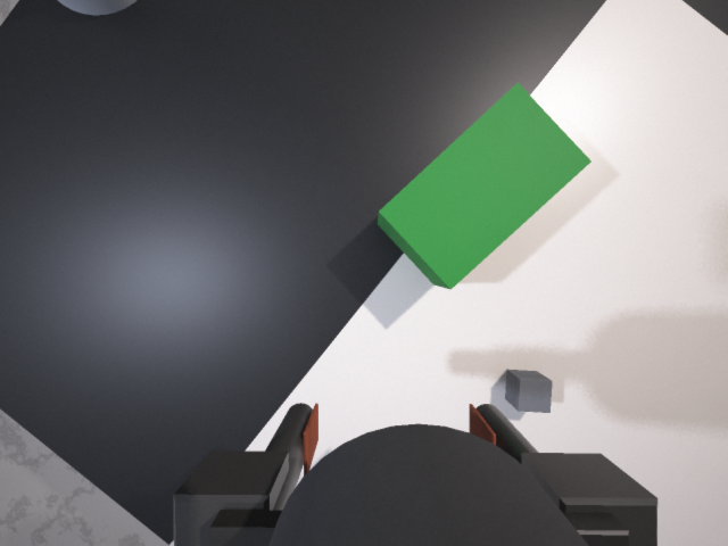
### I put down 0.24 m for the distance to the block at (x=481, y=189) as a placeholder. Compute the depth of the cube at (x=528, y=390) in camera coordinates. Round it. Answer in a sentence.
The cube at (x=528, y=390) is at a depth of 0.21 m.

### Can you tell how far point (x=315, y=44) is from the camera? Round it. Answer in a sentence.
Measured from the camera, point (x=315, y=44) is 0.23 m away.

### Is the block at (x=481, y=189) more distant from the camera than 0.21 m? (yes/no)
no

